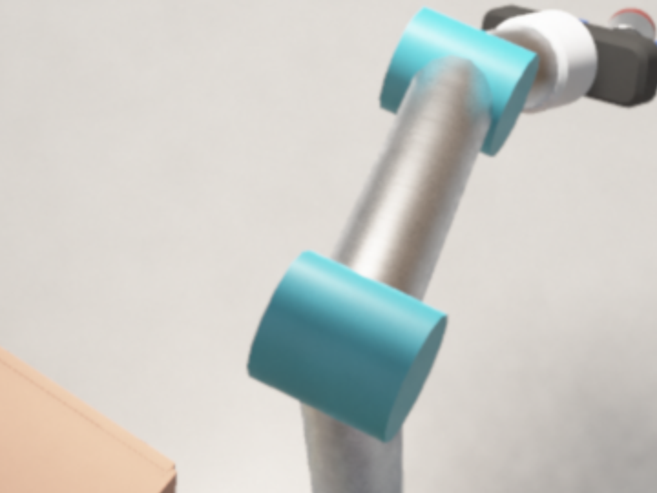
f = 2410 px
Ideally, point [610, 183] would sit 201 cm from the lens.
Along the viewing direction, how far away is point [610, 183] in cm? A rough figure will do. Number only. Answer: 194
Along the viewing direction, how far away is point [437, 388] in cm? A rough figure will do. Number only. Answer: 182
